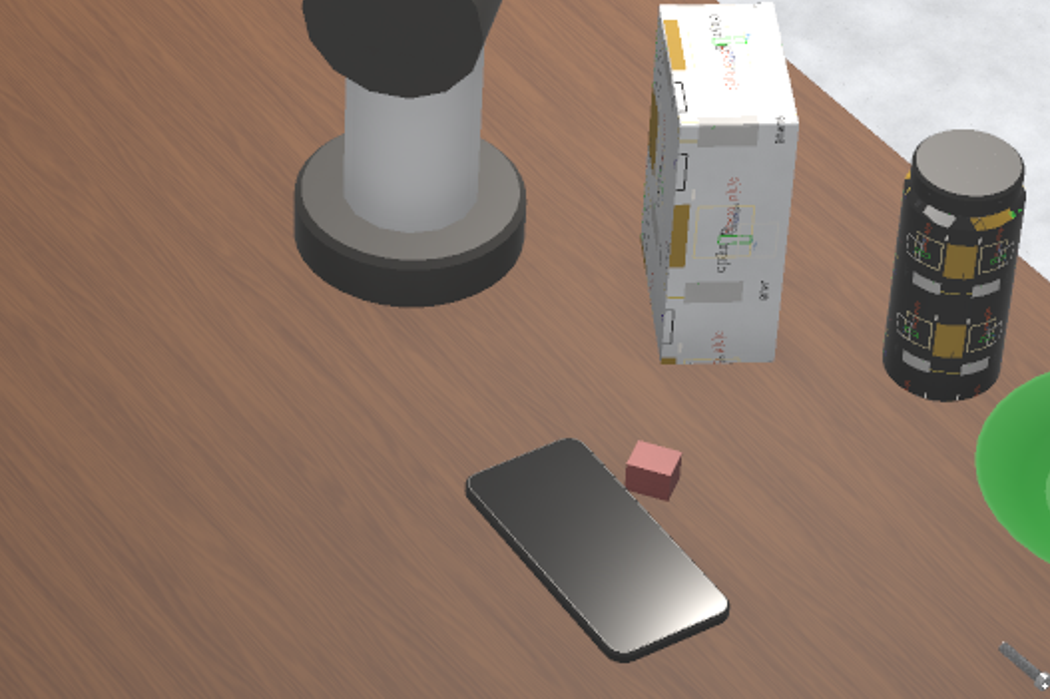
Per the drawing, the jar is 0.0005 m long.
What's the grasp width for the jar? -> 0.06 m
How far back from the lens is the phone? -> 2.34 m
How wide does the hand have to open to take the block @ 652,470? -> 0.03 m
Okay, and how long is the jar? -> I think there's been a mix-up: it looks like 0.15 m, not 0.0005 m.
